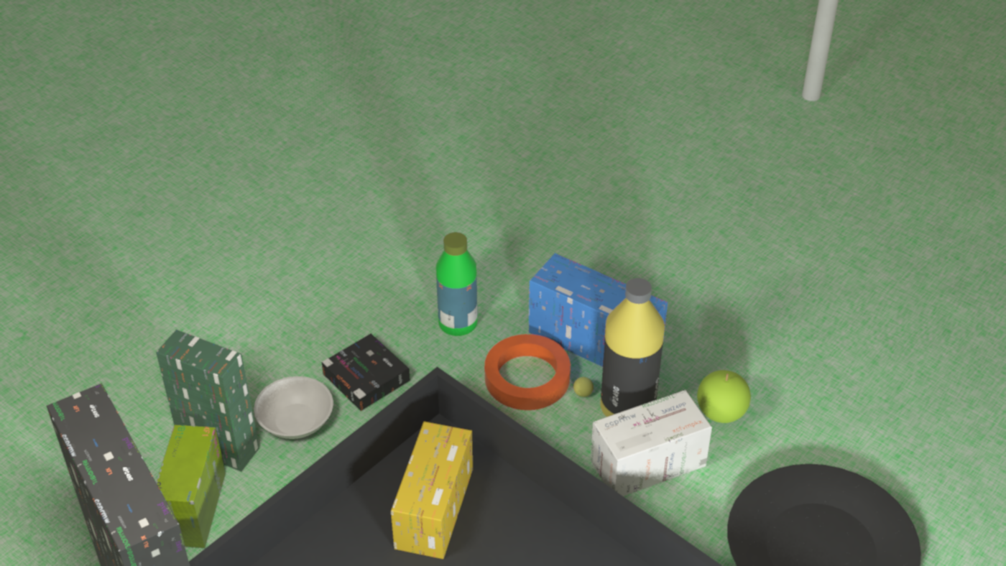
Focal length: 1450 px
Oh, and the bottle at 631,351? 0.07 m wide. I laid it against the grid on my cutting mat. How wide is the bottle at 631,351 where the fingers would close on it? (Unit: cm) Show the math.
Actual size ≈ 7.0 cm (given)
Answer: 7.0 cm
